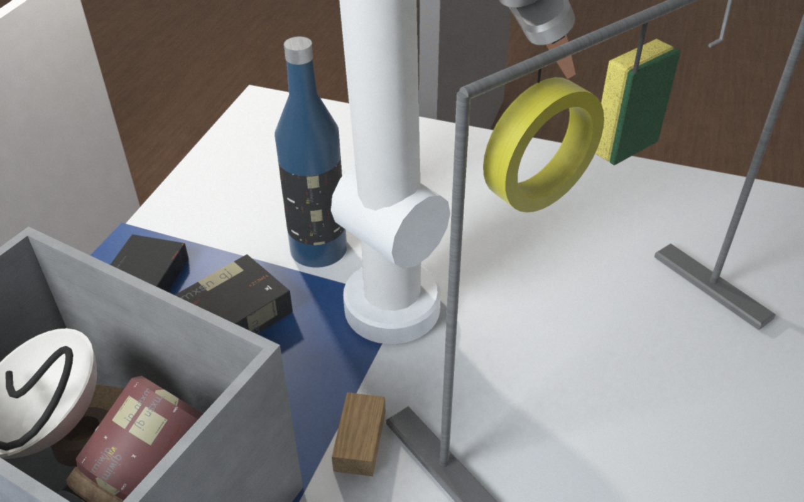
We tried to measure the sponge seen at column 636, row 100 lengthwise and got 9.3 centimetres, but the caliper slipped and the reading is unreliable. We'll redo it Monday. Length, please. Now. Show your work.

Depth ≈ 69.6 cm
Edge pixels: (618, 162), (648, 42)
Size in the image = √((648 - 618)² + (162 - 42)²) = 124 px
Focal length ≈ 820 px
Actual size = depth · size in the image / focal length = 69.6 · 124 / 820 = 10.5 cm
